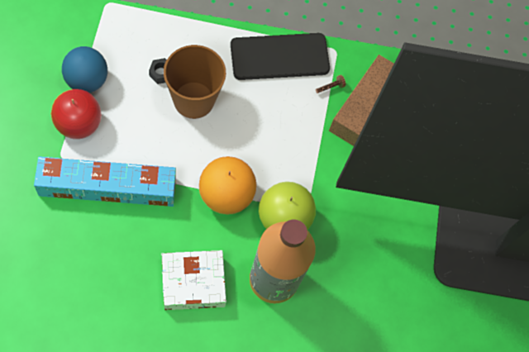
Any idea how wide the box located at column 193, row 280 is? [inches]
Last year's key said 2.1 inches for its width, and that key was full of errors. about 3.2 inches
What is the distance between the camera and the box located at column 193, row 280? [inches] about 42.1 inches
